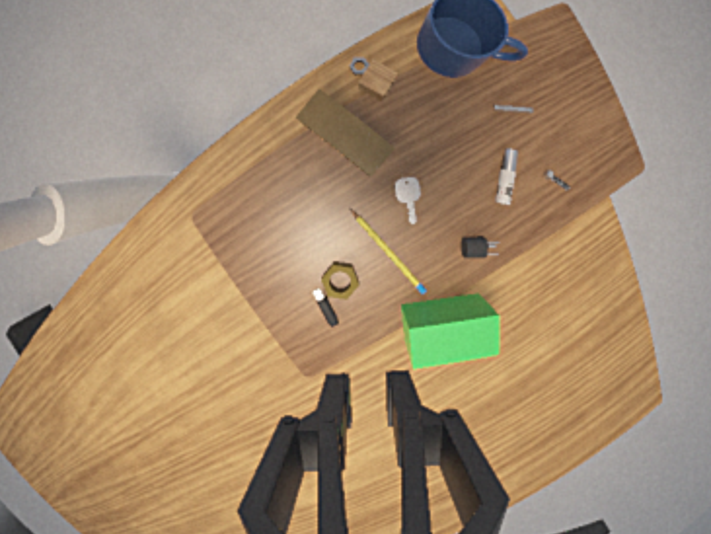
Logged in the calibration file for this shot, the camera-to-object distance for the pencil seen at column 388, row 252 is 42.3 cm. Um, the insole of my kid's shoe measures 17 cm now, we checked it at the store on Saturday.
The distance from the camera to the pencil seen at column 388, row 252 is 42.3 cm.
